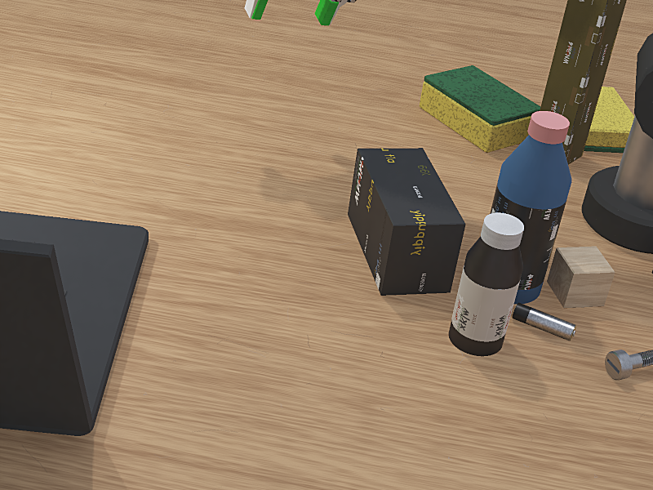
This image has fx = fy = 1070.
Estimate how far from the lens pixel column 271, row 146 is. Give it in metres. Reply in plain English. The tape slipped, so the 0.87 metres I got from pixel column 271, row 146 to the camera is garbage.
It's roughly 1.076 metres from the lens.

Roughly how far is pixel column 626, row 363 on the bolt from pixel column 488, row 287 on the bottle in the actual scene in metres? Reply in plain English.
It's about 0.125 metres.

